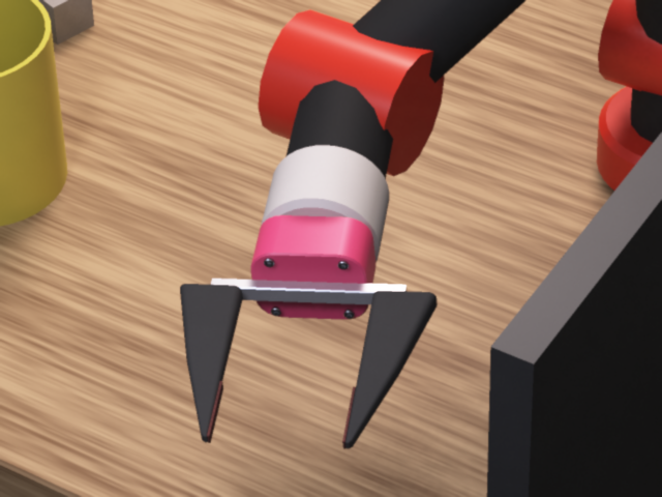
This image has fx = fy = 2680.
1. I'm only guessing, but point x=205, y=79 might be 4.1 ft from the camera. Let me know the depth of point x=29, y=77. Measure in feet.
4.8
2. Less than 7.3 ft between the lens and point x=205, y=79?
yep
